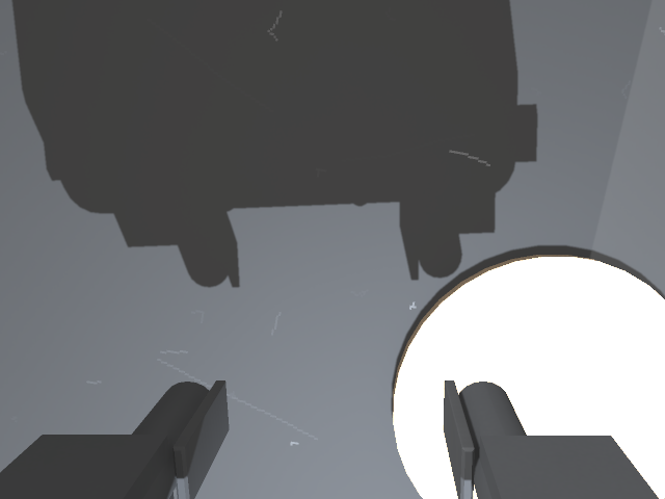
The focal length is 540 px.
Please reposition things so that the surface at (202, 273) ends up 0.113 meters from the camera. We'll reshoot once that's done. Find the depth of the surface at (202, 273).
0.156 meters
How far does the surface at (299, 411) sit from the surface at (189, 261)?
0.054 meters
